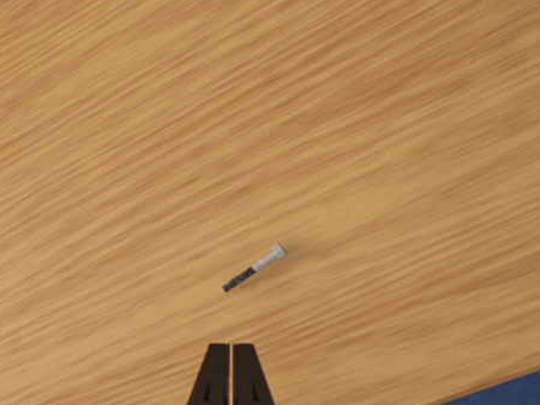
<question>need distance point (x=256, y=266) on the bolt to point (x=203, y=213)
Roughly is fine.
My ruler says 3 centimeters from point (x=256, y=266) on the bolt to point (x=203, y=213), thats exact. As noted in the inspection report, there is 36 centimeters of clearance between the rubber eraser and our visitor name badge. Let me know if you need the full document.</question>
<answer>3 centimeters</answer>
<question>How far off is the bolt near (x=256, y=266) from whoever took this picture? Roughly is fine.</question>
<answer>~16 centimeters</answer>
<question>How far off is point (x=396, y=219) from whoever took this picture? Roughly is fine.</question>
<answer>~15 centimeters</answer>
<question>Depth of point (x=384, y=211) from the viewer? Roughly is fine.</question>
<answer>~16 centimeters</answer>
